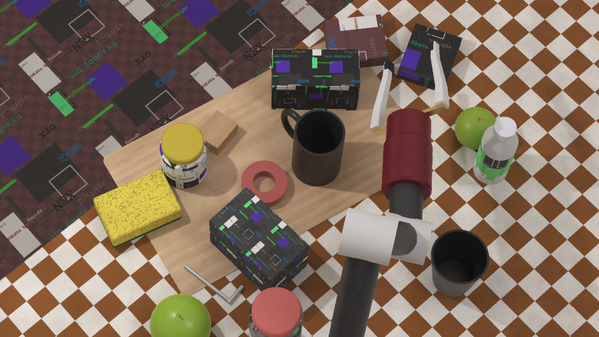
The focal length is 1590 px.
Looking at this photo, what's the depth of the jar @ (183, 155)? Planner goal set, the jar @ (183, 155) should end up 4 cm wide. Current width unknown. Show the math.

True span ≈ 6.2 cm
Edges: (160, 156), (206, 154)
Span in pixels = √((206 - 160)² + (156 - 154)²) = 46 px
Depth = focal length × true span / span in pixels = 1590 × 6.2 / 46 = 214.3 cm
